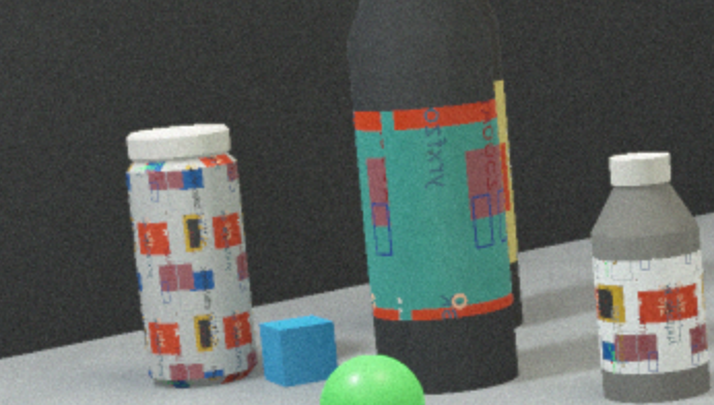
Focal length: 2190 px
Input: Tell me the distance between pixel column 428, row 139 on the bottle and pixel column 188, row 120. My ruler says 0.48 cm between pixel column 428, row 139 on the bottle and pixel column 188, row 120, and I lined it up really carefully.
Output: I think there's been a mix-up: it looks like 37.7 cm, not 0.48 cm.
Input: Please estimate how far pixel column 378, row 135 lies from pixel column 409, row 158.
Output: 2.1 cm
